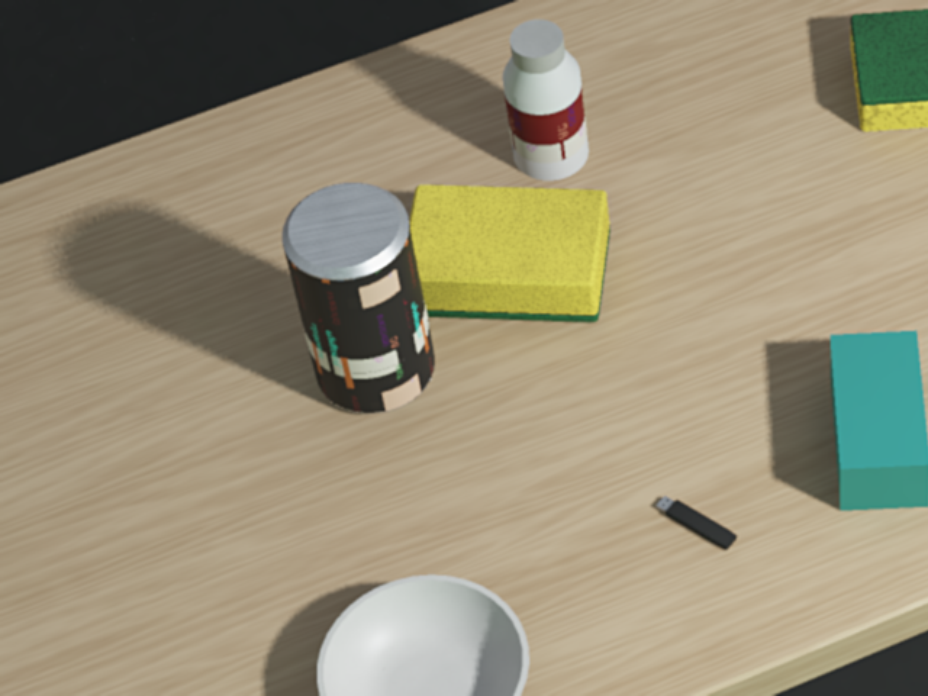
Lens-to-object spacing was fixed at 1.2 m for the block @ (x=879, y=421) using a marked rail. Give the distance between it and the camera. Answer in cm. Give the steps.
Distance from the camera ≈ 120.0 cm (your figure)
Answer: 120.0 cm
